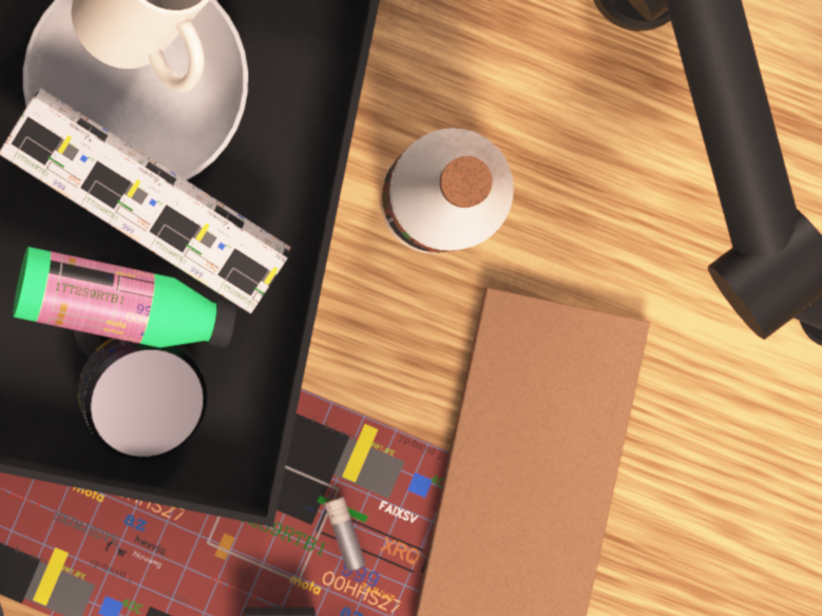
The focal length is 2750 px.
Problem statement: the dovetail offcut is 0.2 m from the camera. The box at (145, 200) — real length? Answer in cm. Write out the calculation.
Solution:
Distance ≈ 183.1 cm
Edge pixels: (19, 120), (272, 281)
Span in pixels = sqrt((272 - 19)^2 + (281 - 120)^2) = 300 px
Physical span = distance * span in pixels / focal length = 183.1 * 300 / 2750 = 20.0 cm
